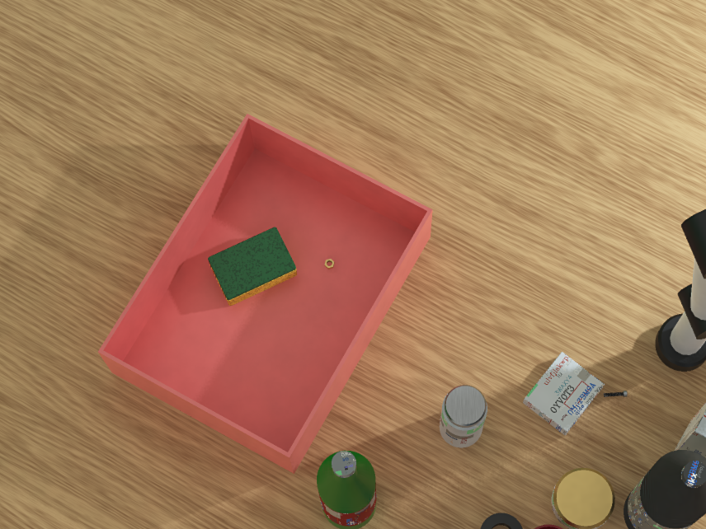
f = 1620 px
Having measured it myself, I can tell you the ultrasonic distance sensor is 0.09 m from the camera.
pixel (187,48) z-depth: 2.48 m
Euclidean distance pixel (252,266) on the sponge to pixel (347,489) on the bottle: 0.42 m
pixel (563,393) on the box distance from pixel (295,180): 0.51 m
